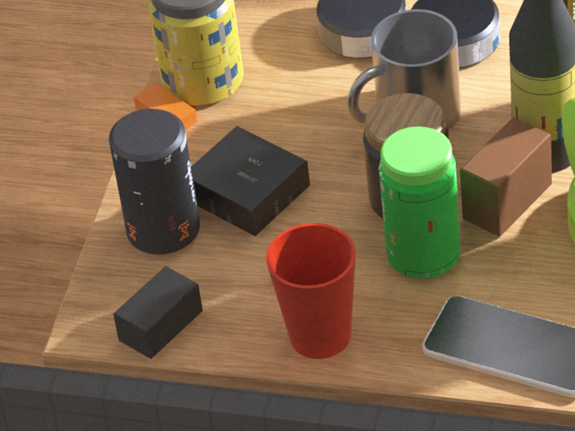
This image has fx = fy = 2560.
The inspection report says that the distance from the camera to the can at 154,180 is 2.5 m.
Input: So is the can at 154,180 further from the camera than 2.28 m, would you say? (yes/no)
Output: Yes.
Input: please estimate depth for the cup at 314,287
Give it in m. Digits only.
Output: 2.37
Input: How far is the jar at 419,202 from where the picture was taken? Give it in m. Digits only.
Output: 2.44
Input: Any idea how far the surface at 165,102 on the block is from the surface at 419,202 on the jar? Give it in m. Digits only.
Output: 0.39
